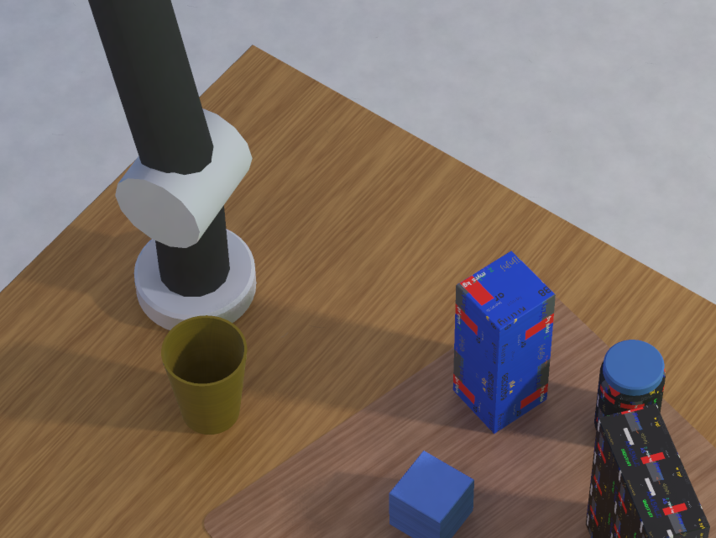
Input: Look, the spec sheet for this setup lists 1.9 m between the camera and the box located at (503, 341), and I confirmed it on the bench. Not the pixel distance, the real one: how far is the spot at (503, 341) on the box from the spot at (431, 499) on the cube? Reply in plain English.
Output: Straight-line distance, the spot at (503, 341) on the box to the spot at (431, 499) on the cube: 0.13 m.
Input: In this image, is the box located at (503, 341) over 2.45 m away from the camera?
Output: No
